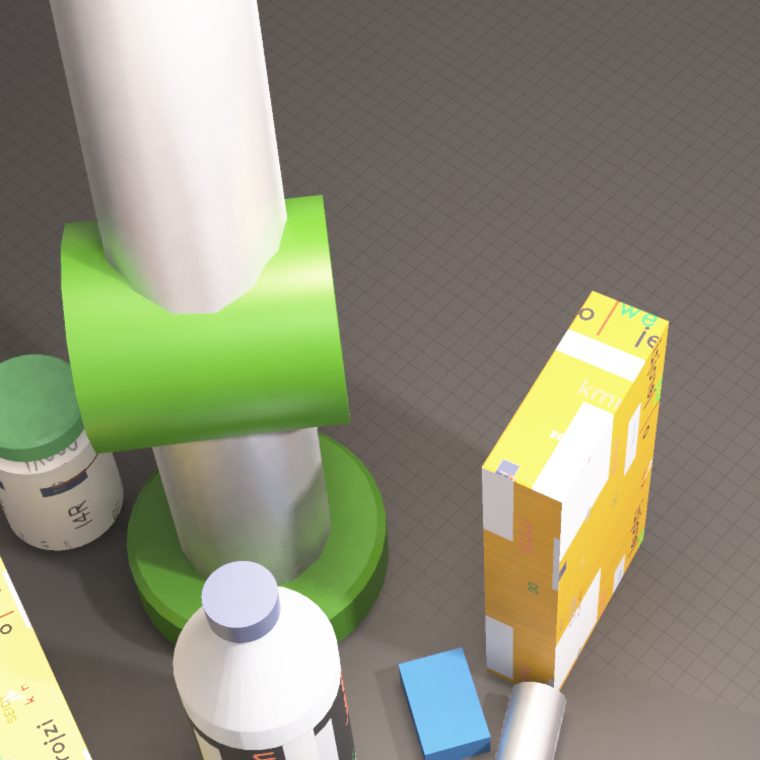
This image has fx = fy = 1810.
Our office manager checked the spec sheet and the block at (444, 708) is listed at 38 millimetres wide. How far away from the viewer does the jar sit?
995 millimetres.
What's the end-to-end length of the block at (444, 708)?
60 millimetres.
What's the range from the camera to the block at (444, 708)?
The camera is 999 millimetres from the block at (444, 708).
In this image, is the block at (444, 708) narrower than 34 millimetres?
no
